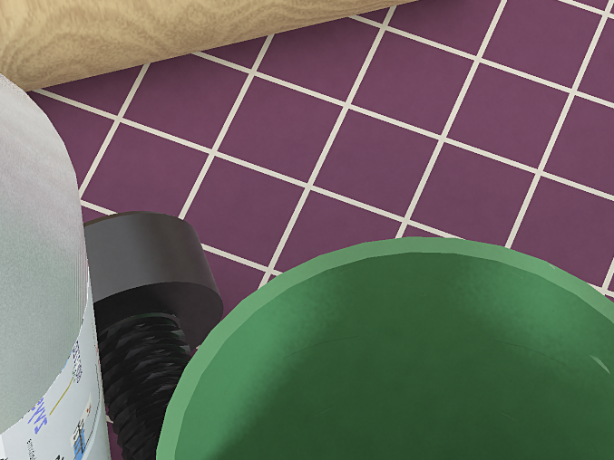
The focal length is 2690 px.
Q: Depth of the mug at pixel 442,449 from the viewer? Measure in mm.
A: 520 millimeters
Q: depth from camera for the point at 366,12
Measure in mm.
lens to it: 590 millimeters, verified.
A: 590 millimeters
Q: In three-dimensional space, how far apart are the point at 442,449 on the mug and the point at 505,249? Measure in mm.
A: 78 millimeters
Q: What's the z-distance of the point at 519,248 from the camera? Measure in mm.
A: 570 millimeters
